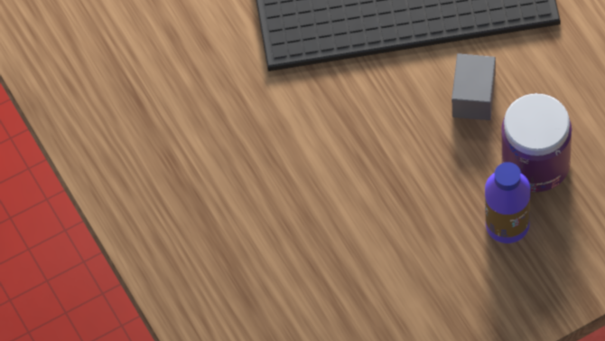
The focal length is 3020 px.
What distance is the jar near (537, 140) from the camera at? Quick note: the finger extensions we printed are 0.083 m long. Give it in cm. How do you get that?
Physical size ≈ 11.8 cm
Opposite edges: (536, 94), (536, 191)
Size in pixels = 191 − 94 = 97 px
Distance from the camera = focal length × physical size ÷ size in pixels = 3020 × 11.8 ÷ 97 = 367.4 cm
